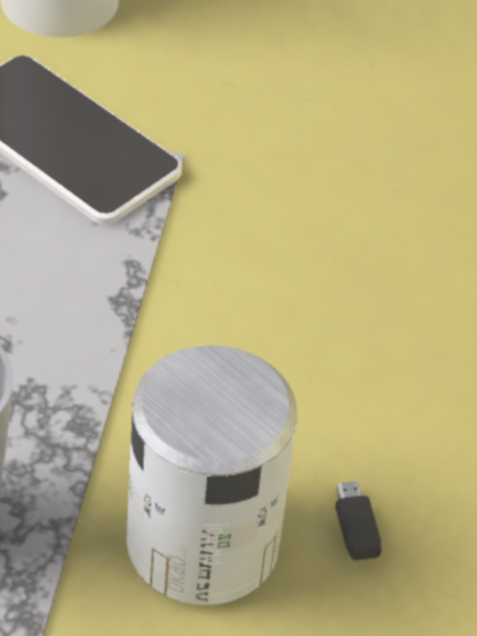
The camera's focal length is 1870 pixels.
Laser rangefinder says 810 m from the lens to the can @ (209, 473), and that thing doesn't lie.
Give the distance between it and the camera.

I think there's been a mix-up: it looks like 813 mm, not 810 m.

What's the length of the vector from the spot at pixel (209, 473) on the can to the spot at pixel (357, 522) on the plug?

about 132 mm

